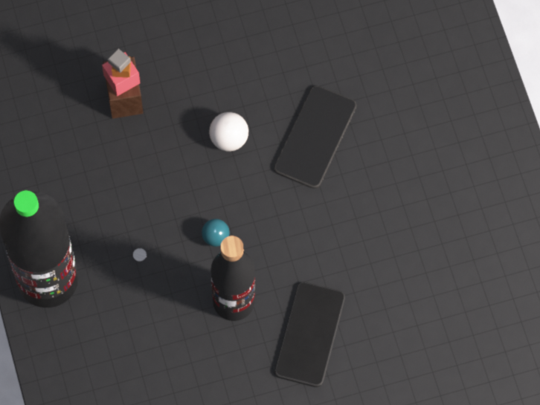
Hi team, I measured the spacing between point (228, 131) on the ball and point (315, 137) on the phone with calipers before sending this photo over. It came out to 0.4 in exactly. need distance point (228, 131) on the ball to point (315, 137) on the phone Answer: About 0.4 ft, going by the photo. Is 0.4 in a typo?
